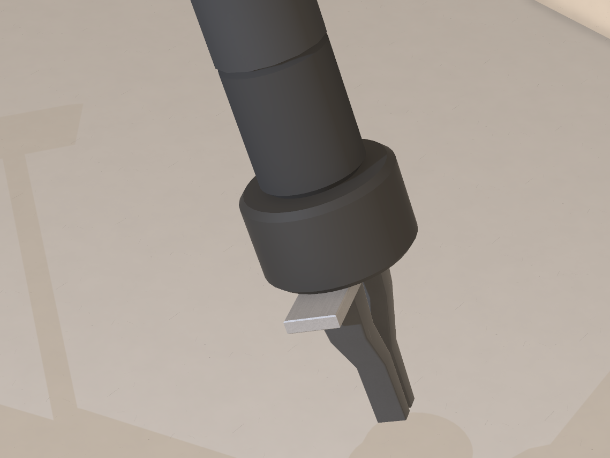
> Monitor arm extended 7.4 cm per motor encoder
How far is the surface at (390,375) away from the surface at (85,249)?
244.8 cm
